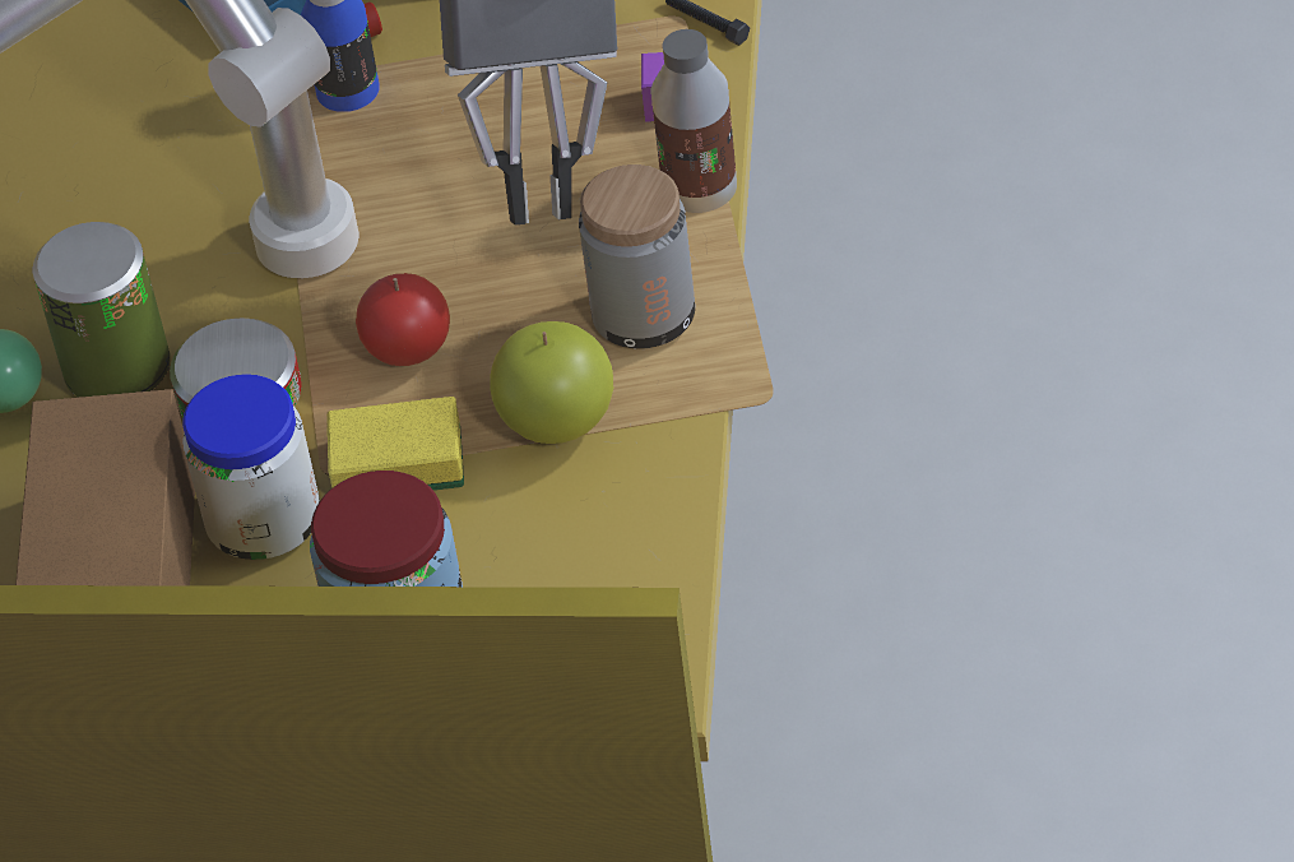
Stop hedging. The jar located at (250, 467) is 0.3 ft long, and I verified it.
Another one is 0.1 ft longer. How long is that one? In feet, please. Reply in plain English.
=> Going by the figure you gave, it's 0.4 ft.
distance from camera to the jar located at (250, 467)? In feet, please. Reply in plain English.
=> Depth: 5.7 ft.
